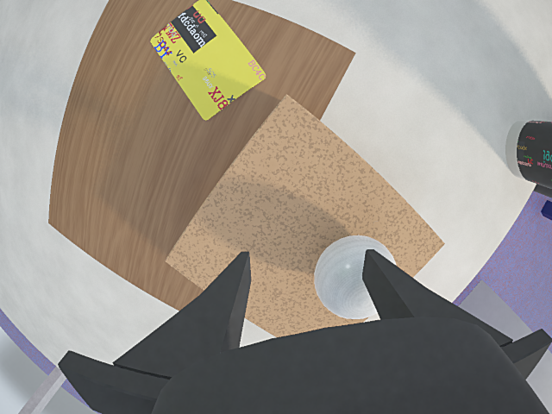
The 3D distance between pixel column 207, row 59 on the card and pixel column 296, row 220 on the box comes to 0.128 m.
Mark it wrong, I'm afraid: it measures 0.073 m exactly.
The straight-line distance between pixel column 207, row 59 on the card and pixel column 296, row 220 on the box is 0.073 m.
